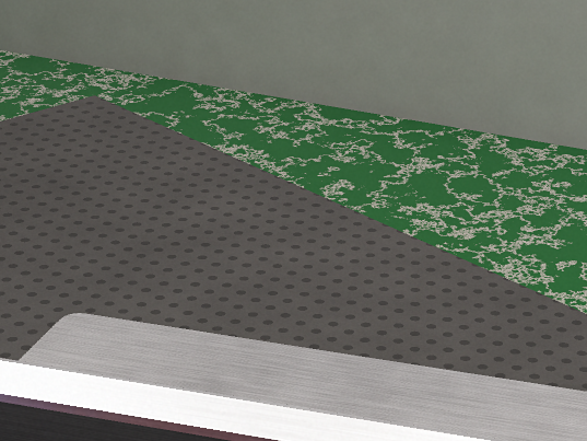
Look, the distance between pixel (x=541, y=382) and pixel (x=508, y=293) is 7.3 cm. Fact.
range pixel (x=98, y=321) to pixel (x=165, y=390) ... 38.3 cm
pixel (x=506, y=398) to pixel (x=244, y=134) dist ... 240.6 cm
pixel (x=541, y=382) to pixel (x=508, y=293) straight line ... 7.3 cm
